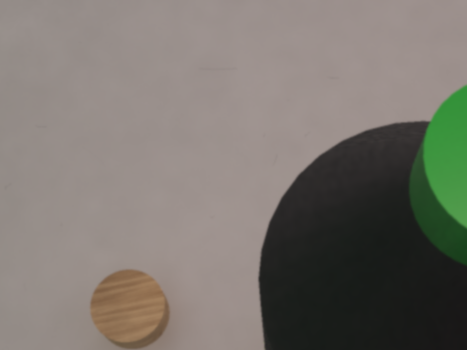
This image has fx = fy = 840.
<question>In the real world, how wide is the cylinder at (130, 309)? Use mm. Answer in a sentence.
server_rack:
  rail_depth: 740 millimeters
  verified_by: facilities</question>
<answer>It measures about 41 millimeters.</answer>
